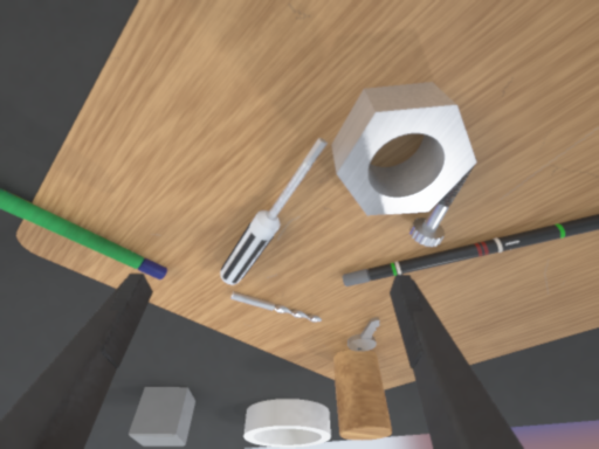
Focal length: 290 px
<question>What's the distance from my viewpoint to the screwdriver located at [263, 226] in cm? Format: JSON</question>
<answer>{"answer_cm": 12.4}</answer>
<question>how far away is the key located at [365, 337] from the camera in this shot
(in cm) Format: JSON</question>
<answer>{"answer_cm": 20.9}</answer>
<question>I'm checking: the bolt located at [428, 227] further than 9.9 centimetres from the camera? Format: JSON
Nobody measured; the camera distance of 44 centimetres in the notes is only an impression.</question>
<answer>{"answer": true}</answer>
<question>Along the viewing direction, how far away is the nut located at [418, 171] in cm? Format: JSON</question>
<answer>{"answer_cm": 10.7}</answer>
